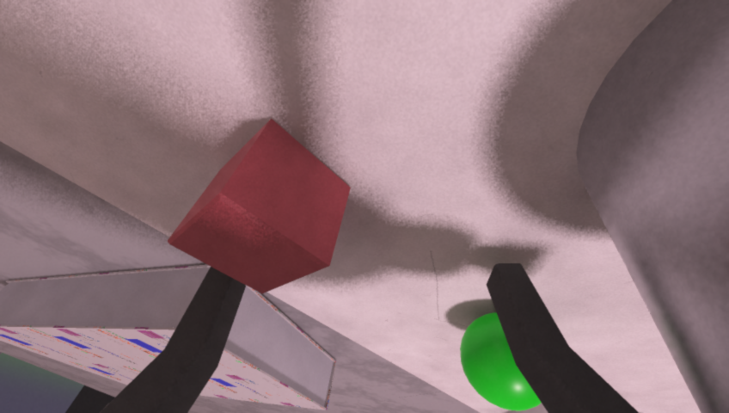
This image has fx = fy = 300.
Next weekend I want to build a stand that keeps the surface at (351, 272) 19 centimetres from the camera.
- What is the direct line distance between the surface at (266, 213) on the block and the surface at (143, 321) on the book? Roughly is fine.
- Roughly 13 centimetres.
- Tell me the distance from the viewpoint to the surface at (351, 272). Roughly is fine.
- Roughly 14 centimetres.
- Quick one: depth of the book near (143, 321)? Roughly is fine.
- Roughly 15 centimetres.
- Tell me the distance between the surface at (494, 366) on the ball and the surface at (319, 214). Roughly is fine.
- Roughly 10 centimetres.
